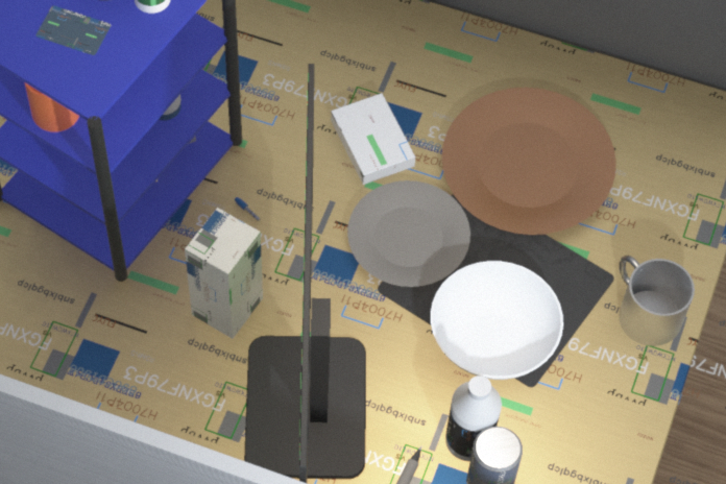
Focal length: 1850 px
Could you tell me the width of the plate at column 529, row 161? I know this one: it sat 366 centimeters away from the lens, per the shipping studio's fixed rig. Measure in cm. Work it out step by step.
Distance from the camera = 366.0 cm, as given
Opposite edges: (442, 161), (615, 161)
Size in pixels = 615 - 442 = 173 px
Real size = distance from the camera * size in pixels / focal length = 366.0 * 173 / 1850 = 34.2 cm
